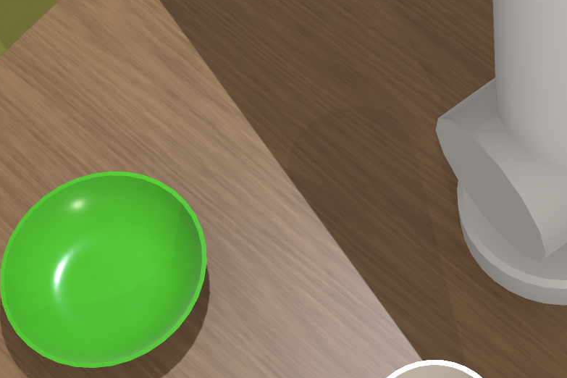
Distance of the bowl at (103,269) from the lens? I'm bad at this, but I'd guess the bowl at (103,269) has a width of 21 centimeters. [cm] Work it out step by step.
Actual size ≈ 13.8 cm
Edge pixels: (27, 345), (178, 194)
Size in pixels = √((178 − 27)² + (345 − 194)²) = 214 px
Focal length ≈ 1530 px
Distance from the camera = focal length × actual size ÷ size in pixels = 1530 × 13.8 ÷ 214 = 98.7 cm
